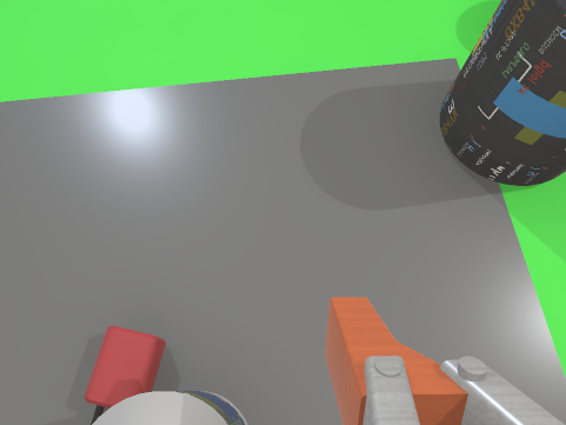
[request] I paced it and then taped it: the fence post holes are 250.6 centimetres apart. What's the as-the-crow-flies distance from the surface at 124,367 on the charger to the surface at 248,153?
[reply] Somewhere around 12.9 centimetres.
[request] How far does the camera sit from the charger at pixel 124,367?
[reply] It's about 19 centimetres away.
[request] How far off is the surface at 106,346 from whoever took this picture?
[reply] Close to 19.3 centimetres.
